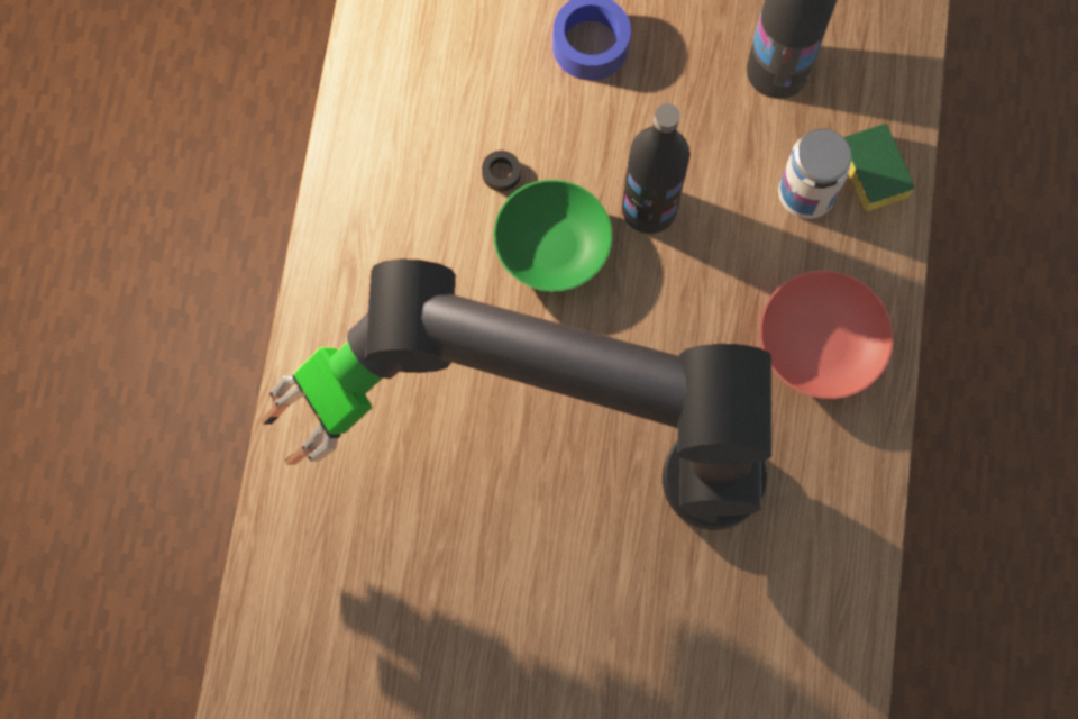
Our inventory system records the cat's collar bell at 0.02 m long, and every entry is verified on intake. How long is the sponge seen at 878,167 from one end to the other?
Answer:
Probably 0.11 m.
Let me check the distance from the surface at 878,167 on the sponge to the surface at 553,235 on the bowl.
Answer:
That's roughly 0.45 m.
